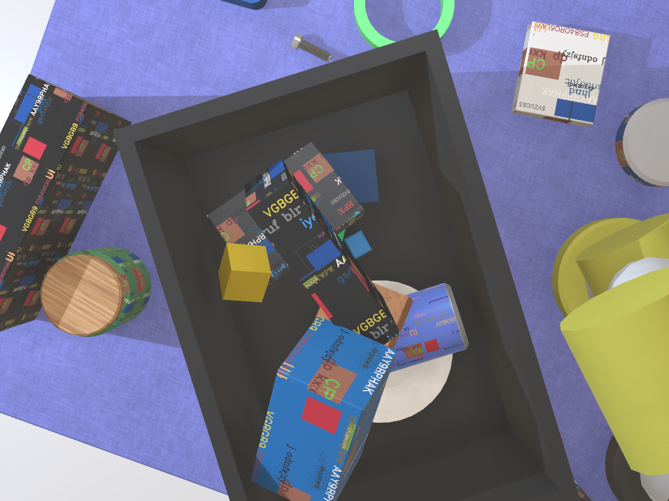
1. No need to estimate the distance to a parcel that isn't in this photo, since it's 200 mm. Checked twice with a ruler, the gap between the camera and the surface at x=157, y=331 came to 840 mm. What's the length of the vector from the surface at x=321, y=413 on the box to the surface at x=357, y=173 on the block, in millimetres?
249 mm
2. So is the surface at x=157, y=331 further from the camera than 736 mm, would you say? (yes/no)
yes
